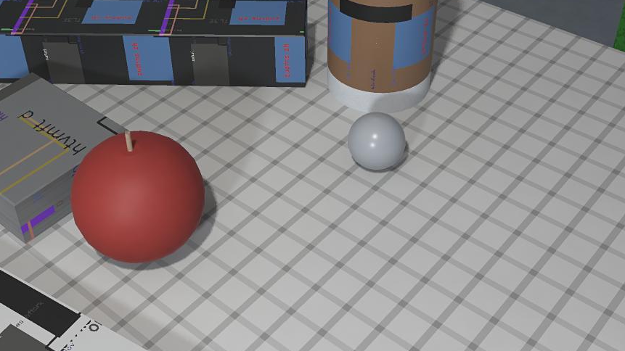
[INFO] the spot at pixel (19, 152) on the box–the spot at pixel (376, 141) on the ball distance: 182 millimetres
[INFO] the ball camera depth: 436 millimetres
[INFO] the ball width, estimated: 29 millimetres
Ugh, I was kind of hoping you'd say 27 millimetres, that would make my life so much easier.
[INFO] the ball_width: 29 millimetres
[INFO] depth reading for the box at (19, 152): 437 millimetres
